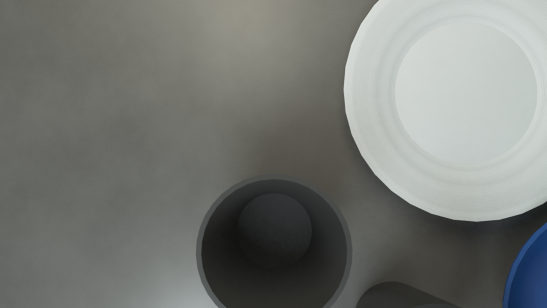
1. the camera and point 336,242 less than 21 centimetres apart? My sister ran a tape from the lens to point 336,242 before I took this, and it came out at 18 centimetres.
yep
